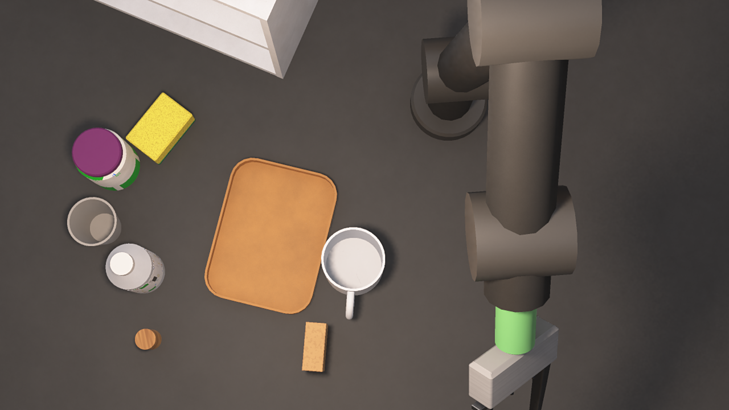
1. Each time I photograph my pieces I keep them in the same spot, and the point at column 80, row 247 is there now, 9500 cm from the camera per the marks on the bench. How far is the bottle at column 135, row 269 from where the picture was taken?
Approx. 140.6 cm
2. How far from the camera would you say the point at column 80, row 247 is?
That 9500 cm doesn't fit this picture. I'd estimate 153.3 cm.
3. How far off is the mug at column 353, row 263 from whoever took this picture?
Approx. 152.8 cm
